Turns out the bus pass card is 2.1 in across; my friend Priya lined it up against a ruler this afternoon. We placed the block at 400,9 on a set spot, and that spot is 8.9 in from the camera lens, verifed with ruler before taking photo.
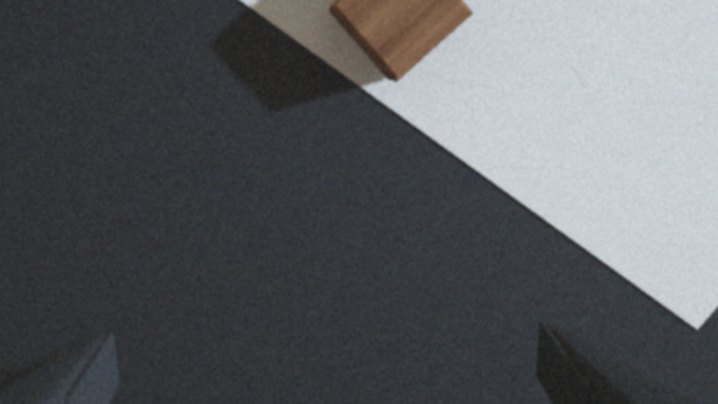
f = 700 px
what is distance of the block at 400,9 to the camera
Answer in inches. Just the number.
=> 8.9
